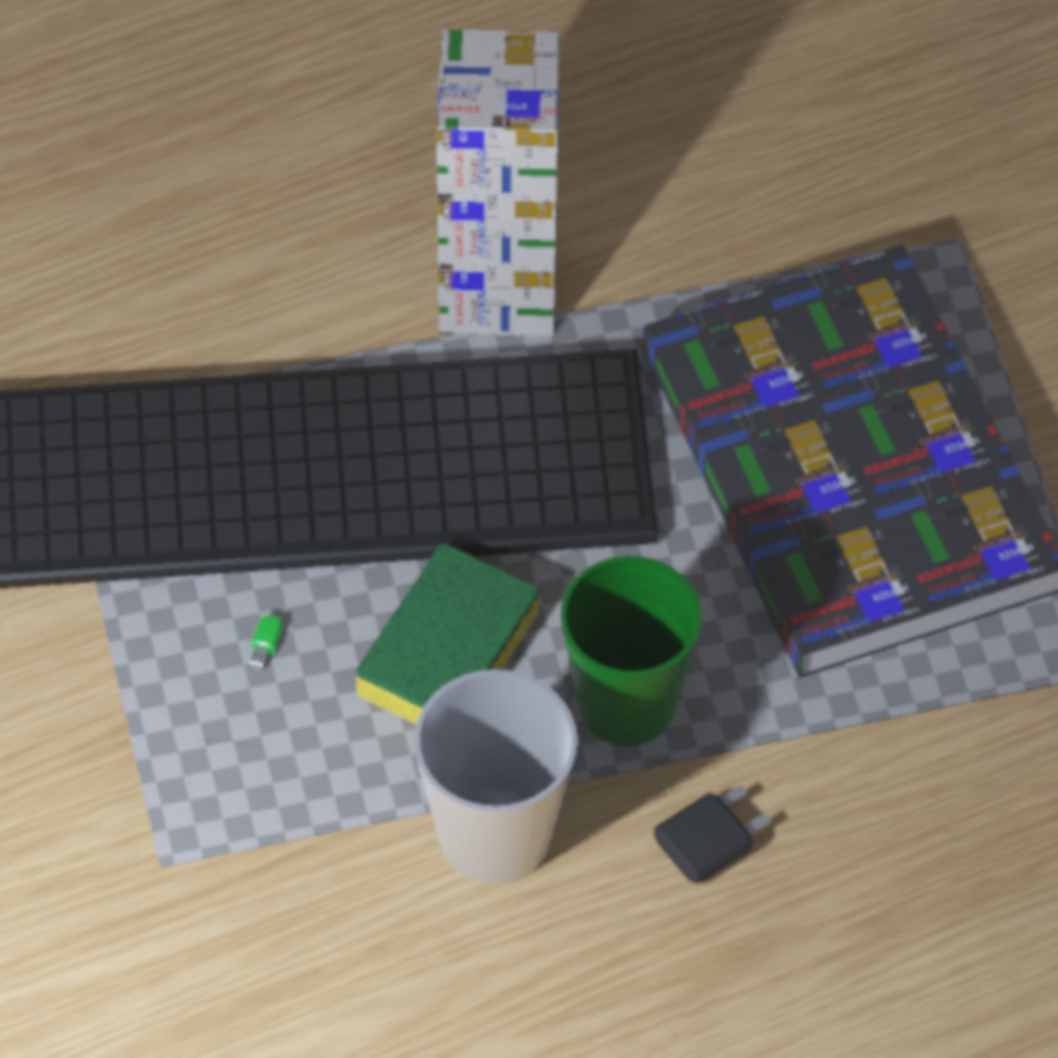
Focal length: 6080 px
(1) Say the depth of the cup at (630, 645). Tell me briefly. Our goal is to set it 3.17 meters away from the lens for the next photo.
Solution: That's 3.45 meters.
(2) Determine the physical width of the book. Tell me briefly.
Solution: Looks like 0.17 meters.
